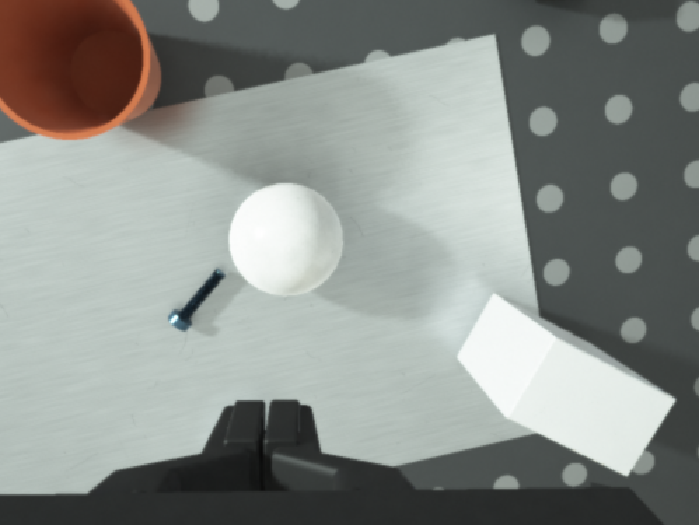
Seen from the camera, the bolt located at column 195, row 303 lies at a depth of 404 mm.
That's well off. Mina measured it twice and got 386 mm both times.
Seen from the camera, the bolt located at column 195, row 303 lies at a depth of 386 mm.
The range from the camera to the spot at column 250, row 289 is 398 mm.
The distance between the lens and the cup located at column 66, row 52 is 351 mm.
